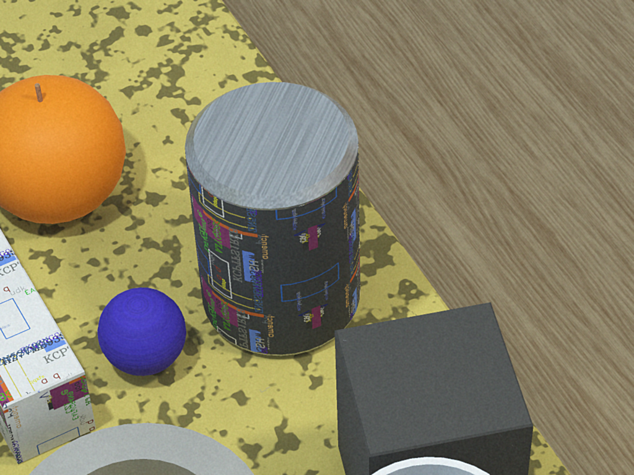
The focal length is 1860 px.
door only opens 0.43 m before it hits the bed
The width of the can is 0.072 m.
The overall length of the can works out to 0.126 m.
